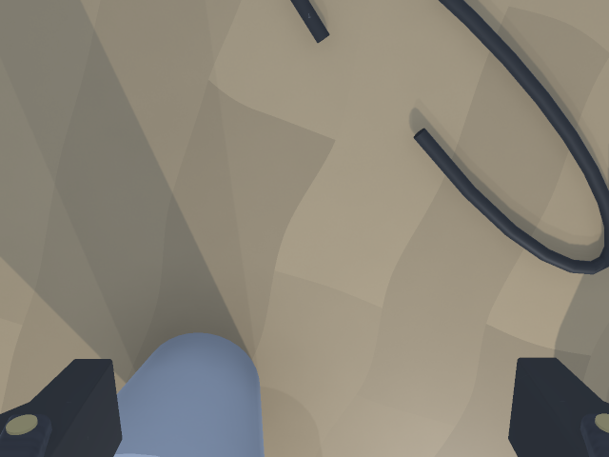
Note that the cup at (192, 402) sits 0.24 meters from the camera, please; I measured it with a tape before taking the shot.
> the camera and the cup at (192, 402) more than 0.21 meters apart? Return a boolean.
True
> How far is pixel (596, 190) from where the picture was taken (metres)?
0.286 meters
